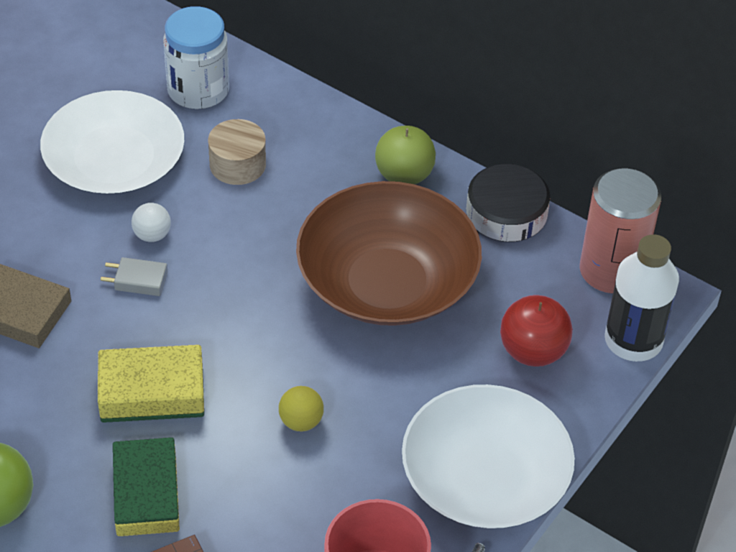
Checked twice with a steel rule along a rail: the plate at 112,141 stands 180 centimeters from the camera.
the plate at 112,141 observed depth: 180 centimeters.
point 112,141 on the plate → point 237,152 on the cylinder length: 14 centimeters.
